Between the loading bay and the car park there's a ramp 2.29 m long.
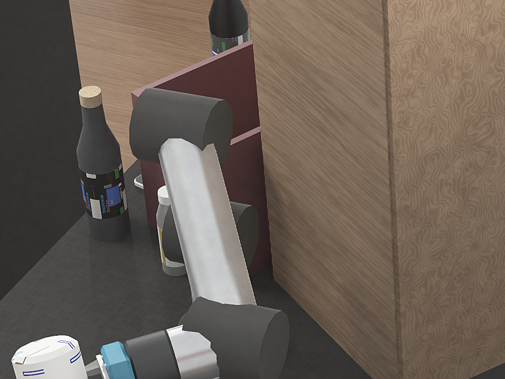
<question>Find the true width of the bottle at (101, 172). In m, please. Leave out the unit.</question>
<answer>0.06</answer>
